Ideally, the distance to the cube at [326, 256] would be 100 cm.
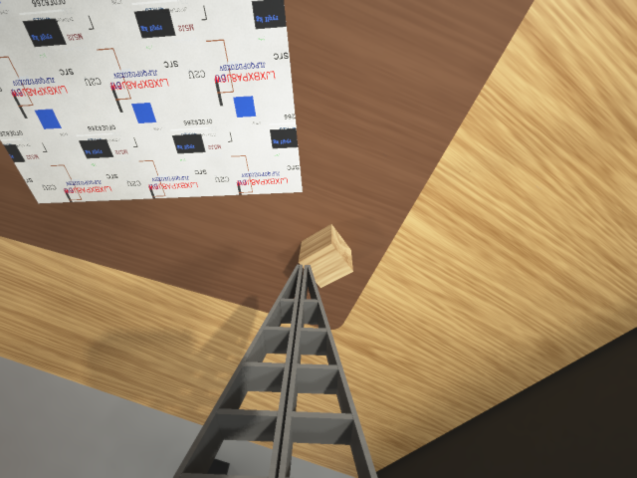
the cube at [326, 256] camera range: 22 cm
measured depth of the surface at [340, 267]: 22 cm
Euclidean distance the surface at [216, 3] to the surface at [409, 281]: 24 cm
